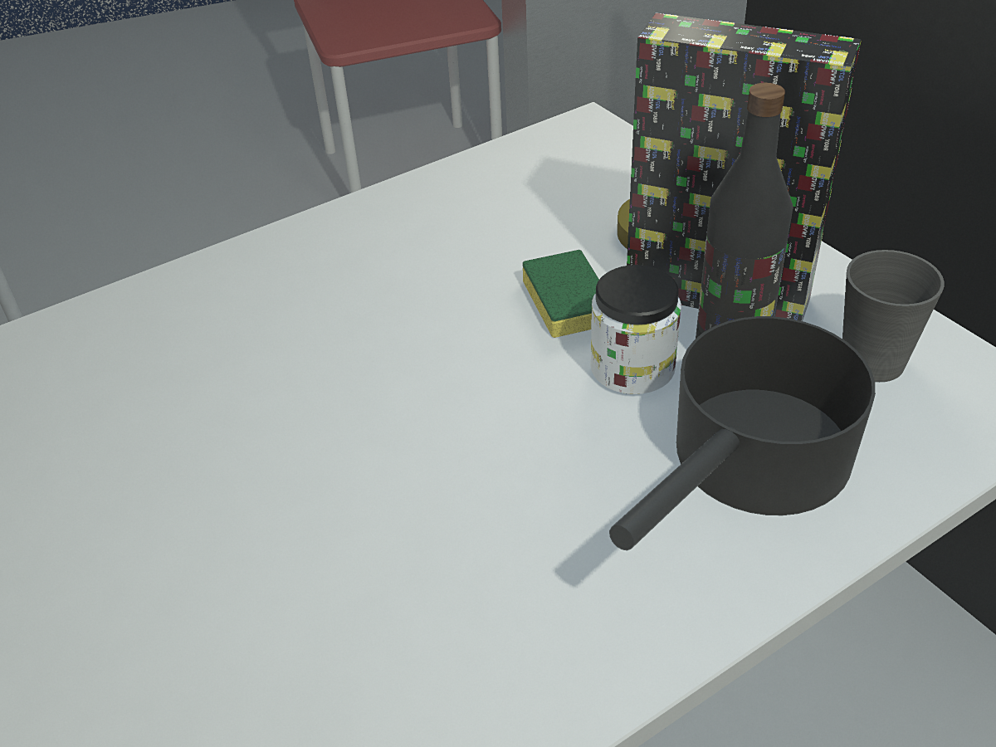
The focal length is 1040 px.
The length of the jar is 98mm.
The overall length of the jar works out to 98mm.
